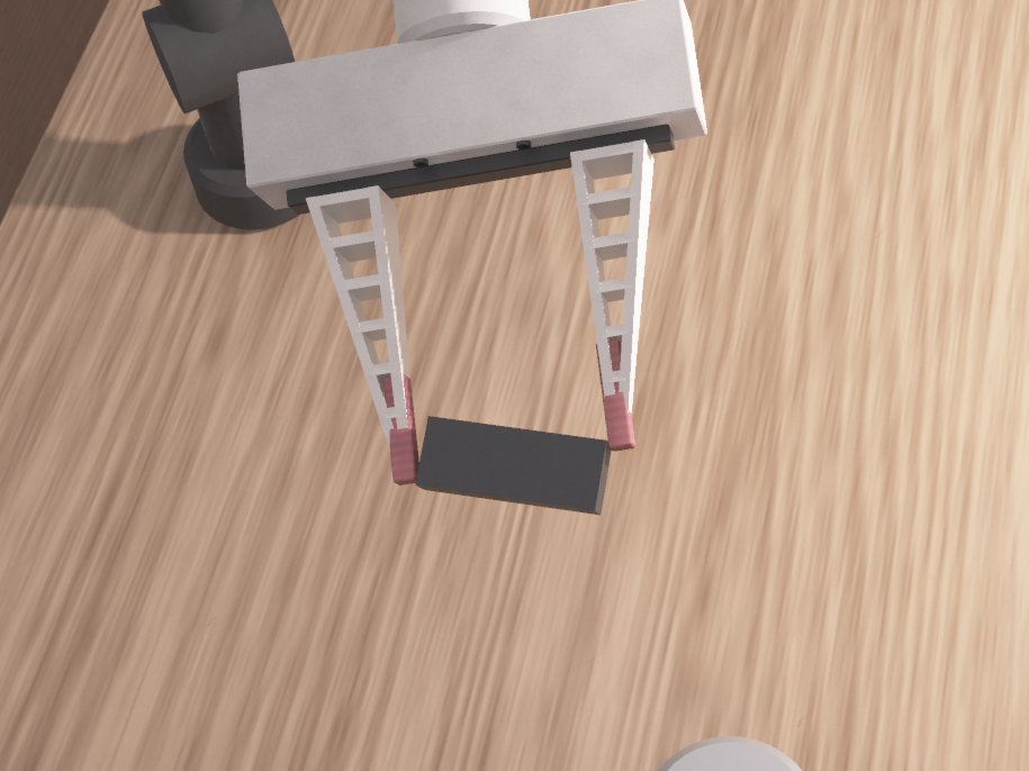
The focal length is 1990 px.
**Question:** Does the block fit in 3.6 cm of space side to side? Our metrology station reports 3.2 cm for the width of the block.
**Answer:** Yes.

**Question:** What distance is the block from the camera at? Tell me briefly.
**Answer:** It's 86.2 cm away.

